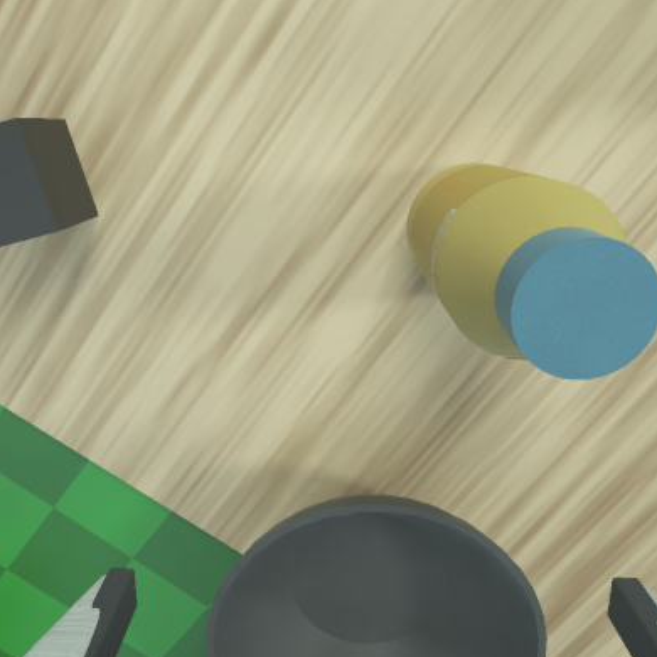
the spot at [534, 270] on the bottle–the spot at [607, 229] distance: 30 millimetres
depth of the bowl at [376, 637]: 280 millimetres
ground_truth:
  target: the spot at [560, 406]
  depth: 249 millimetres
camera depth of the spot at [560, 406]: 249 millimetres
